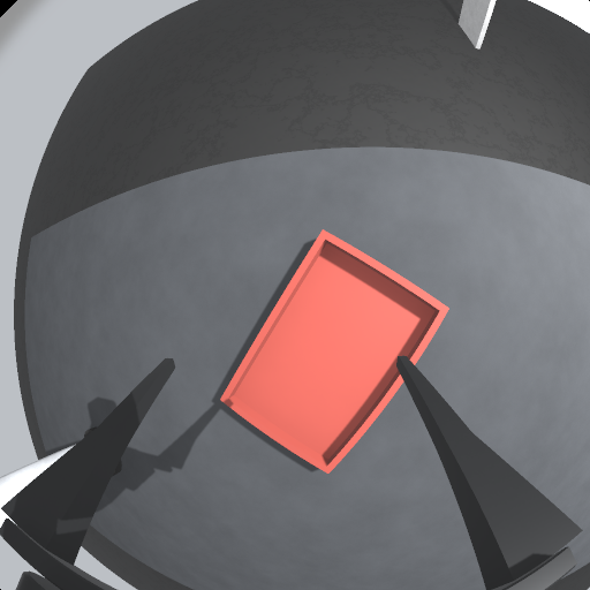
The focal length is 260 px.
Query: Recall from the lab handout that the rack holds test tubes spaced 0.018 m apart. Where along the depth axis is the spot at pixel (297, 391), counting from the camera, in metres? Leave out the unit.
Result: 0.233
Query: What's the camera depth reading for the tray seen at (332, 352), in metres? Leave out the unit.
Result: 0.228
